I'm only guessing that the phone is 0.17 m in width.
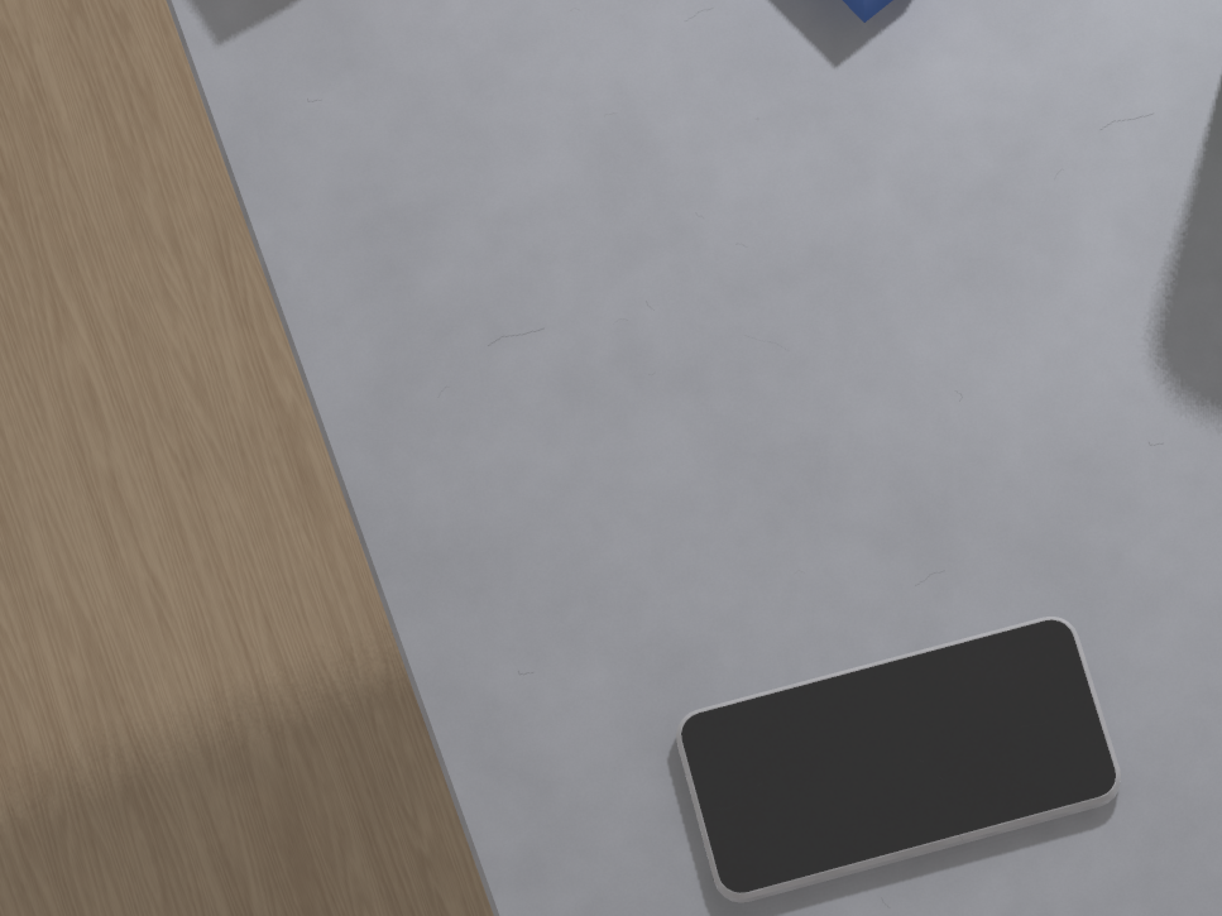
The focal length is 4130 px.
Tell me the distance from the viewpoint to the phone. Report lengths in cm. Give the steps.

Actual size ≈ 7.5 cm
Edges: (873, 663), (924, 853)
Apparent size = √((924 − 873)² + (853 − 663)²) = 197 px
Distance = focal length × actual size ÷ apparent size = 4130 × 7.5 ÷ 197 = 157.2 cm
